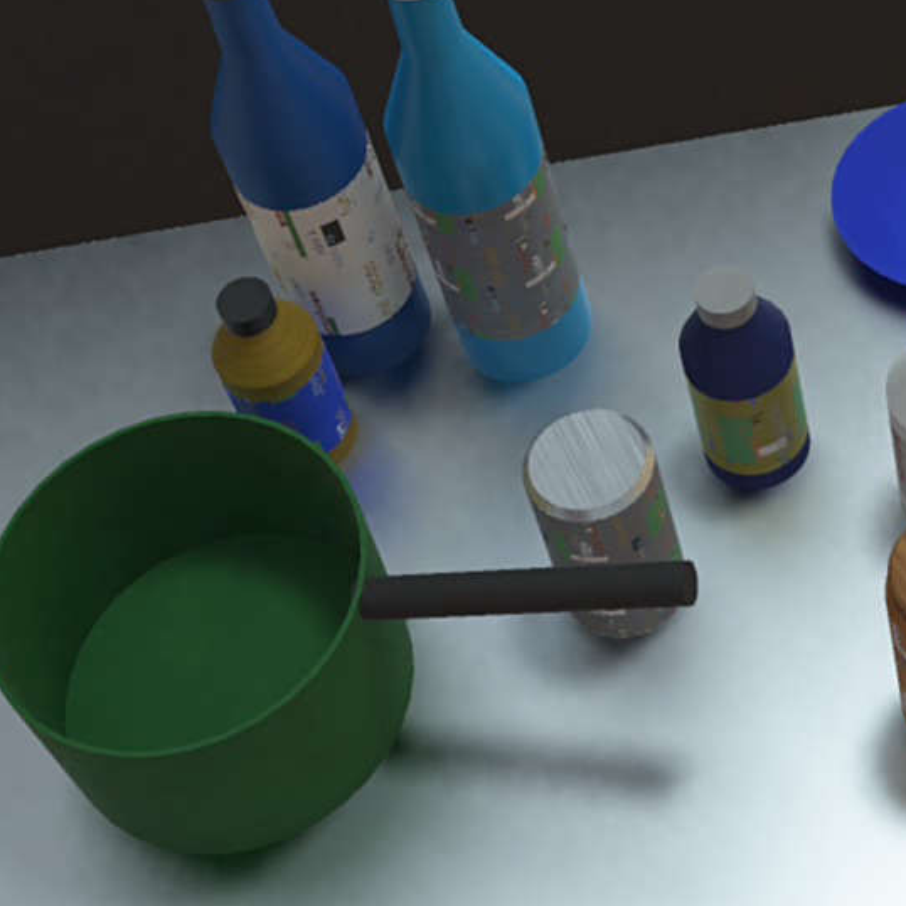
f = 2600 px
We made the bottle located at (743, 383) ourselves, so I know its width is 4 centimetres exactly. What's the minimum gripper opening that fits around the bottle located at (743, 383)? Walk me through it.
Physical span = 4.0 cm (given)
Answer: 4.0 cm
